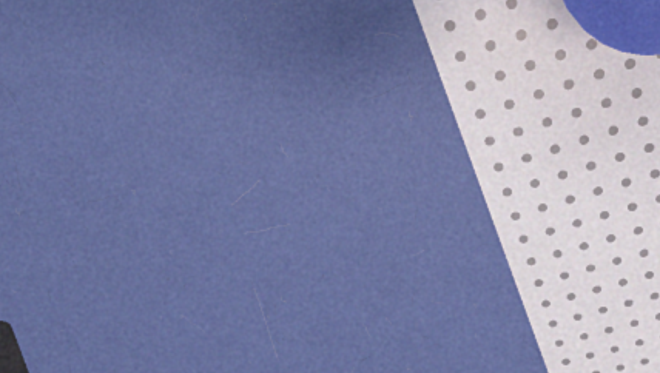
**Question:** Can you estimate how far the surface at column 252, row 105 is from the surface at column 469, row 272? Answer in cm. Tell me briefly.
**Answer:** Around 10.3 cm.

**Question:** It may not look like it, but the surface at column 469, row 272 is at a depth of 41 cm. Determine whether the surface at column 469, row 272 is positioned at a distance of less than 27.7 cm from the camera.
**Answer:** No

